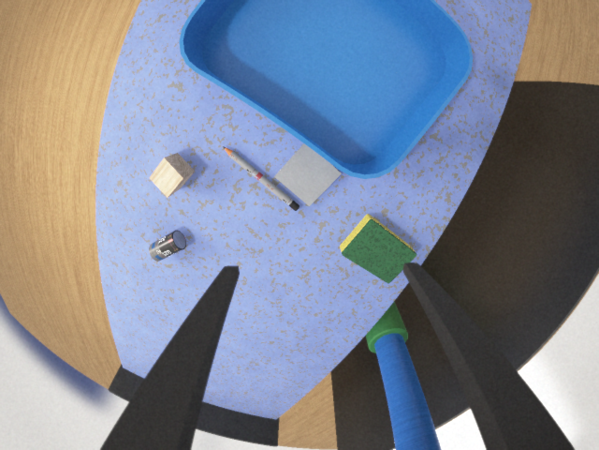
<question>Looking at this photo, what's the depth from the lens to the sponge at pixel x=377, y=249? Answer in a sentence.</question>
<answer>Its depth is about 13.5 inches.</answer>
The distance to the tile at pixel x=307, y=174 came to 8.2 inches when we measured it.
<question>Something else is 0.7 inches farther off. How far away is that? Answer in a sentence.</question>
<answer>It works out to 8.9 inches.</answer>
